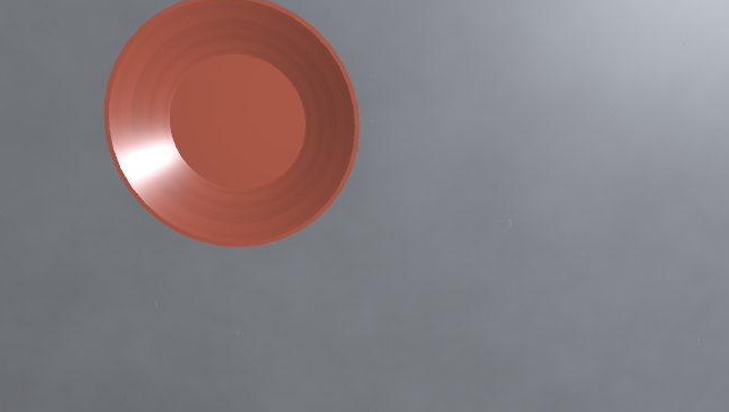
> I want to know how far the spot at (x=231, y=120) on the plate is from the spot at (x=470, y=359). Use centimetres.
25.3
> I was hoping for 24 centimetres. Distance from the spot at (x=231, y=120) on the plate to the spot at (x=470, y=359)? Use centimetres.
25.3
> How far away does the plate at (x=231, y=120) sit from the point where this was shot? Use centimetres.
36.3
